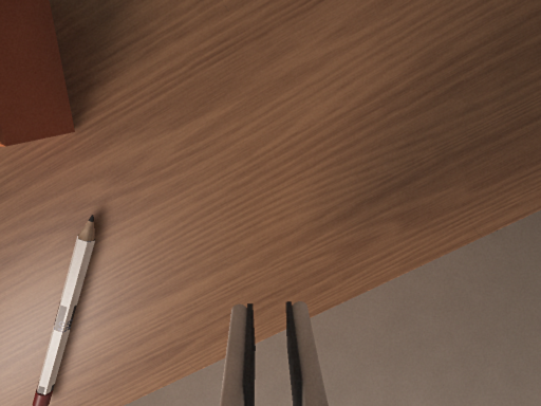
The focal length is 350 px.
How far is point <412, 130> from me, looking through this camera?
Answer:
roughly 16.2 centimetres
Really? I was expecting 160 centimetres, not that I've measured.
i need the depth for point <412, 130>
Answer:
roughly 16.2 centimetres
